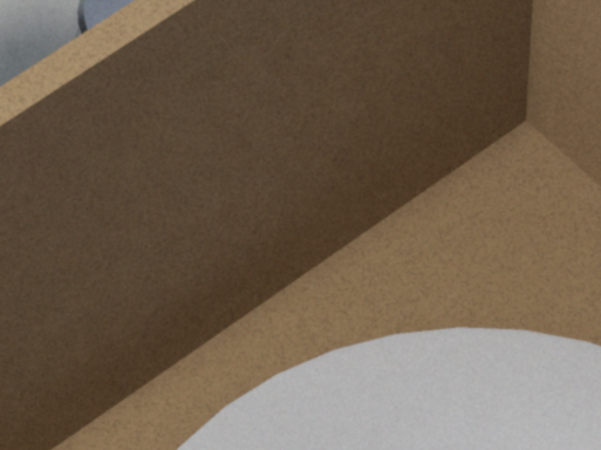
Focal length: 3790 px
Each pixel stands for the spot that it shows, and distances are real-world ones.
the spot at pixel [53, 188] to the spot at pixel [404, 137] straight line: 6 in
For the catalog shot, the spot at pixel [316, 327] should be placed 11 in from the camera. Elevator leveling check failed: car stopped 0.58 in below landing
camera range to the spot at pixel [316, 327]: 47 in
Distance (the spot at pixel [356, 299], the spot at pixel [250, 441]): 3 in
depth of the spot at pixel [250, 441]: 46 in
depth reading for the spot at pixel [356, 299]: 48 in
